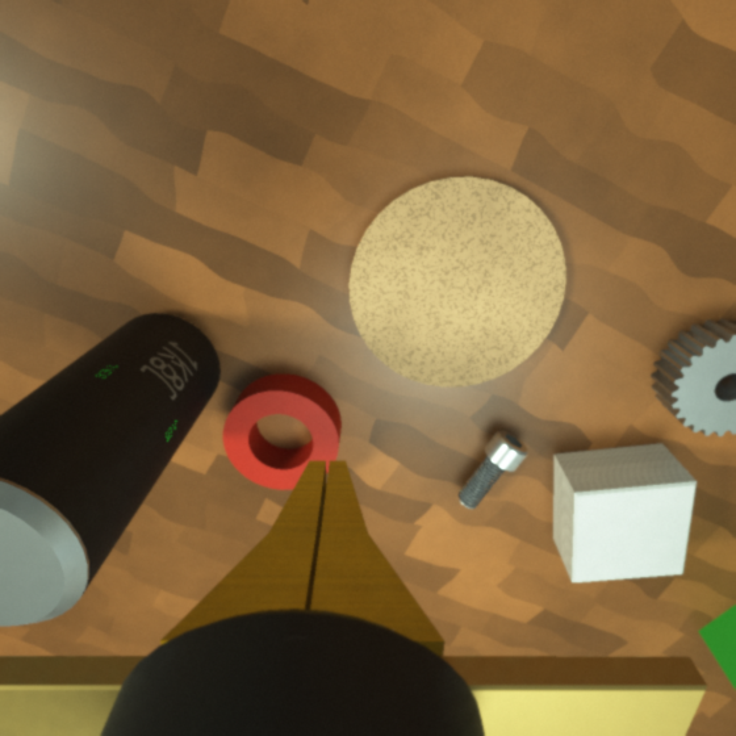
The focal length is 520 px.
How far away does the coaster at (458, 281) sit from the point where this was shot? ~232 millimeters
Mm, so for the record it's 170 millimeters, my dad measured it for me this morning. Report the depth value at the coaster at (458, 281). 170 millimeters
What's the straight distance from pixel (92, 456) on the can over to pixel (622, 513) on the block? ~166 millimeters
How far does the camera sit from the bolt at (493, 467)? ~191 millimeters
